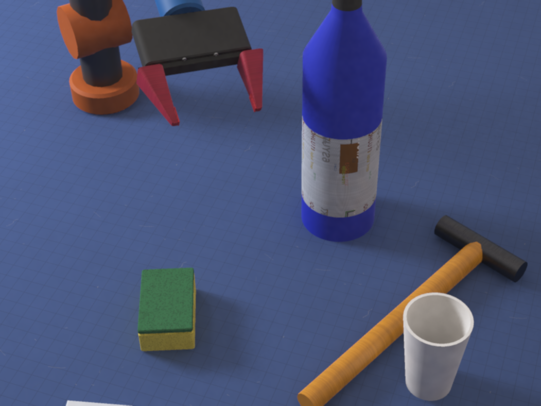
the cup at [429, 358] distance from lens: 93 centimeters
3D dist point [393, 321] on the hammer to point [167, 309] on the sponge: 24 centimeters
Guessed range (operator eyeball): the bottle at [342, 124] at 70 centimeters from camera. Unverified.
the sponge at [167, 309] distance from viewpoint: 103 centimeters
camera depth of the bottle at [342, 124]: 103 centimeters
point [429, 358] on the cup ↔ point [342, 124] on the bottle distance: 26 centimeters
